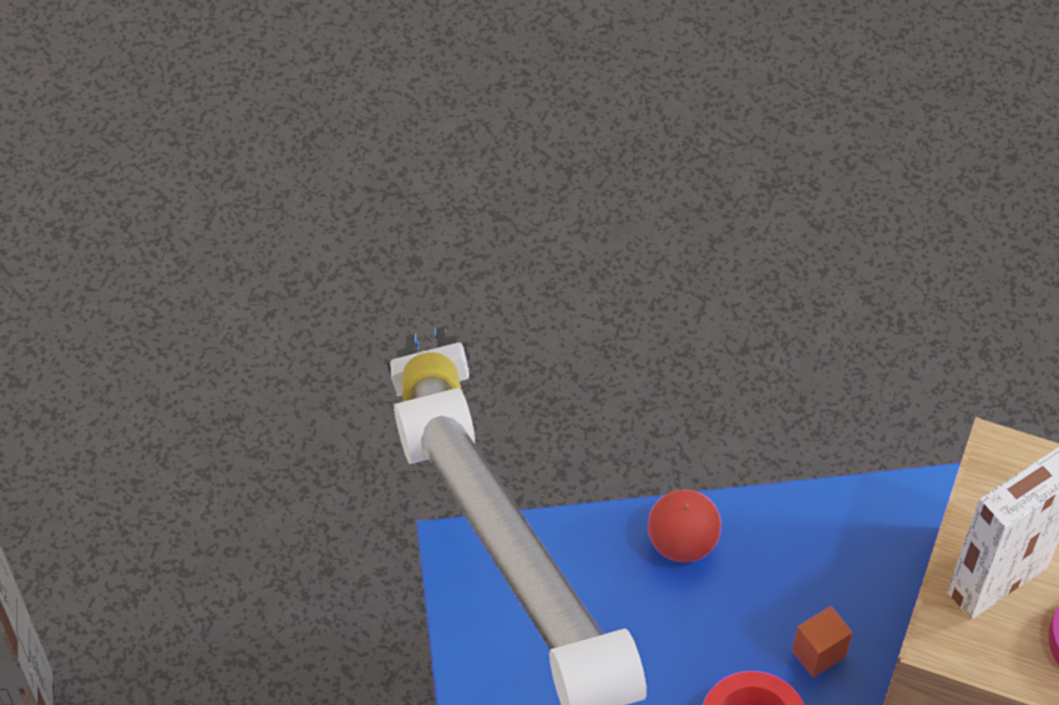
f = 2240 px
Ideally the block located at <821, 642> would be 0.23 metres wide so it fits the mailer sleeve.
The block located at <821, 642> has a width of 0.07 metres.
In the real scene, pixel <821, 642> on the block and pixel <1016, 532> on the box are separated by 0.36 metres, point to point.
